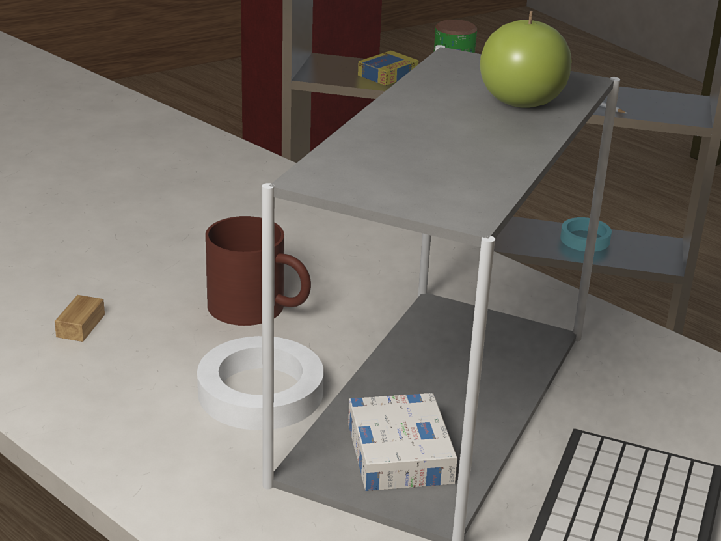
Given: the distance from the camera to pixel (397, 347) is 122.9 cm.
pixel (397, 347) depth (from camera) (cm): 122.9
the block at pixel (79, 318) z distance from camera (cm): 123
